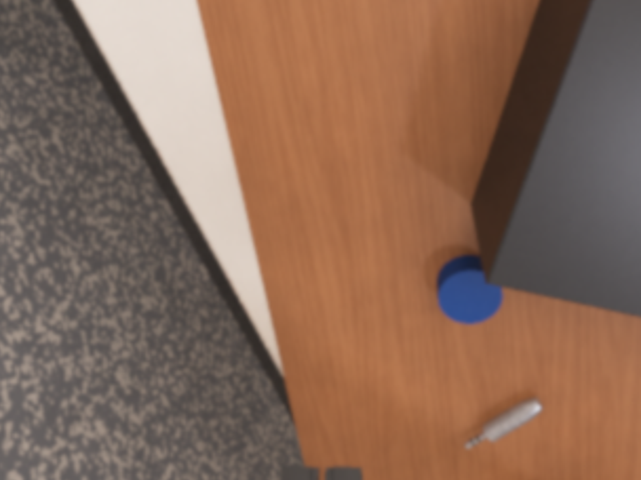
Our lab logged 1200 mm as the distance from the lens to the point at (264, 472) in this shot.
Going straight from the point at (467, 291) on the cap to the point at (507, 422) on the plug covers 92 mm.
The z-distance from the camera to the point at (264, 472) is 1200 mm.
